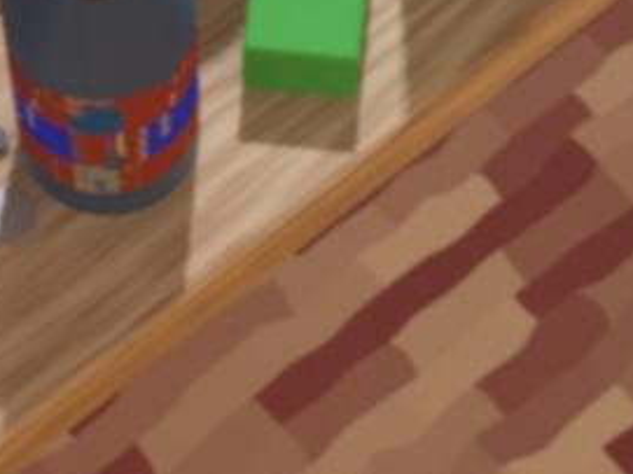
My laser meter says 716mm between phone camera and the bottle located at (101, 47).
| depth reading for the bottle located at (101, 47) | 716mm |
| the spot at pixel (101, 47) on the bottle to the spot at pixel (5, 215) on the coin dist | 83mm |
